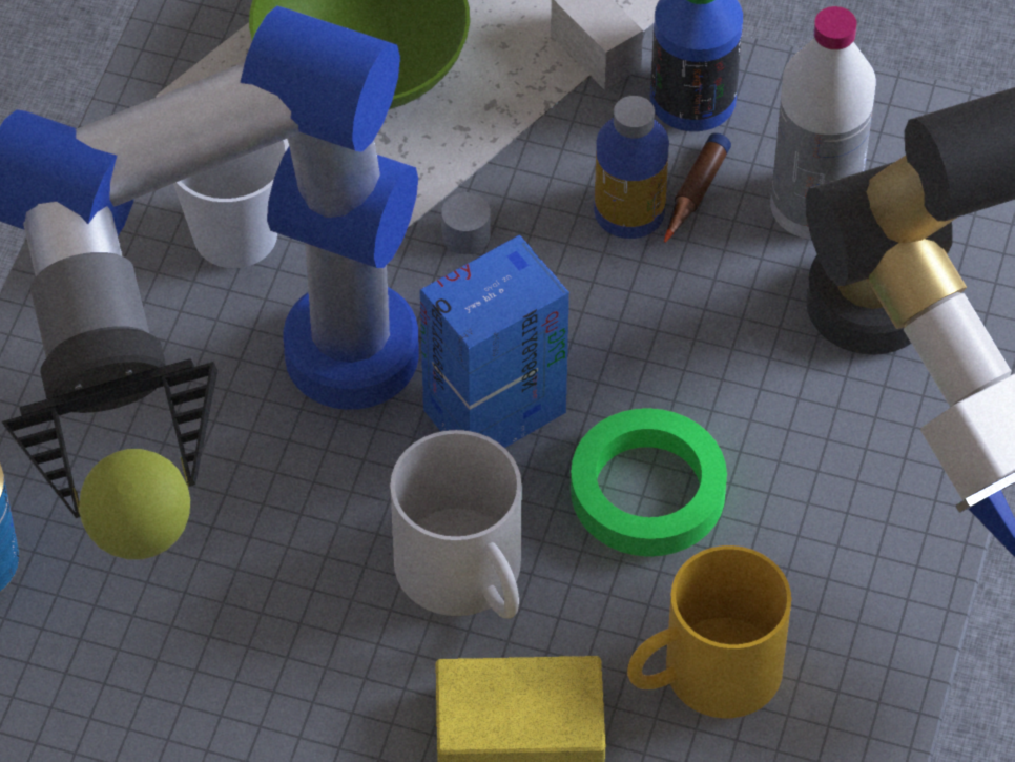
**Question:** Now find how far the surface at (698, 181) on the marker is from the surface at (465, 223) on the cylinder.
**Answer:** 18 cm

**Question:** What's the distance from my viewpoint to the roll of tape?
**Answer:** 260 cm

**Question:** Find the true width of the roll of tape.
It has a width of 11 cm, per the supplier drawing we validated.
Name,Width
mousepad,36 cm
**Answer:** 11 cm

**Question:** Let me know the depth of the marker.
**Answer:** 276 cm

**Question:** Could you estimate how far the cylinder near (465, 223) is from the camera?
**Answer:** 272 cm

